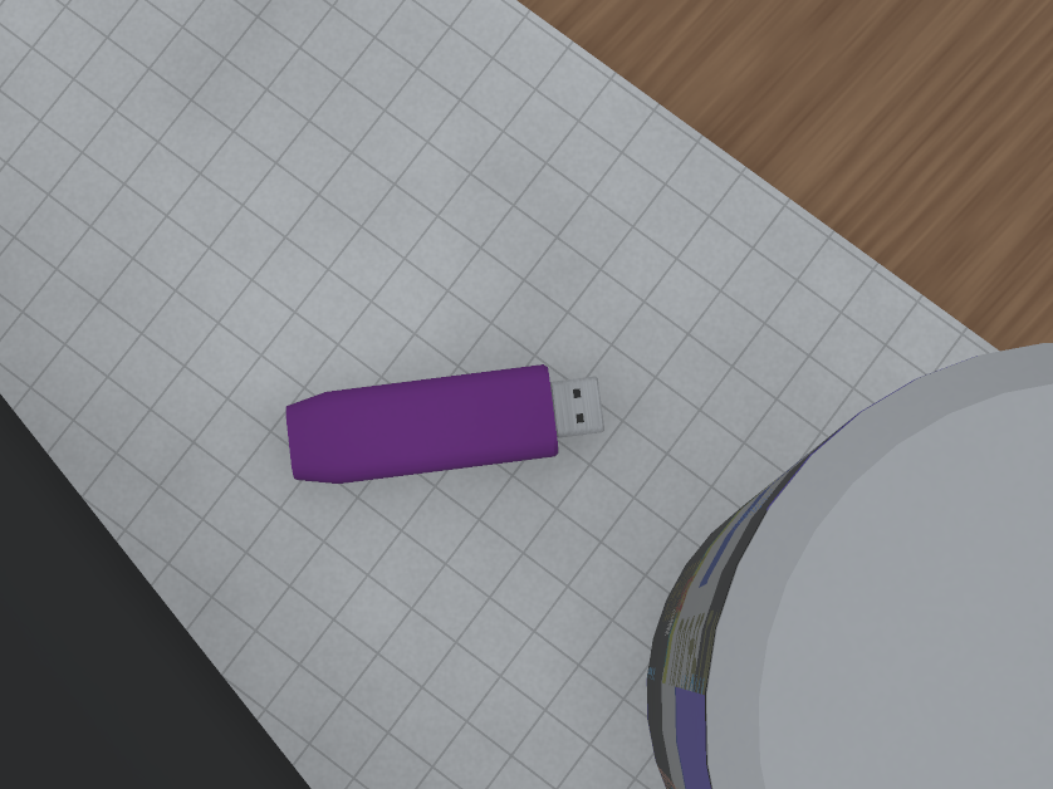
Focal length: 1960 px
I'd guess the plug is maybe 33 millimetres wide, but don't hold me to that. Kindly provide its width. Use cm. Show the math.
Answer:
Depth ≈ 28.1 cm
Edges: (439, 377), (450, 469)
Size in the image = √((450 - 439)² + (469 - 377)²) = 93 px
Actual size = depth · size in the image / focal length = 28.1 · 93 / 1960 = 1.3 cm
